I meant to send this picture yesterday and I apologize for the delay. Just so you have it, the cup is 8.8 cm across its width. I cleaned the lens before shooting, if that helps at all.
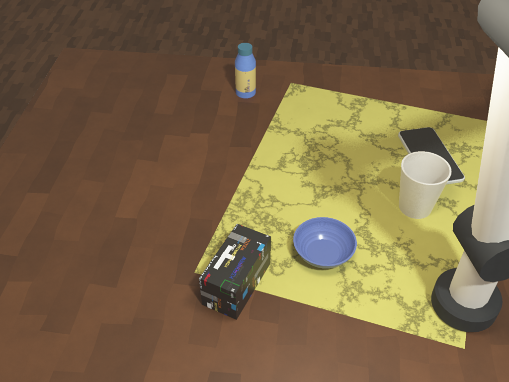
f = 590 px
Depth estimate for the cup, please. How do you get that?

Physical size = 8.8 cm (as stated)
Edge pixels: (400, 174), (440, 194)
Size in pixels = √((440 - 400)² + (194 - 174)²) = 45 px
Distance = focal length · physical size / size in pixels = 590 · 8.8 / 45 = 115.4 cm
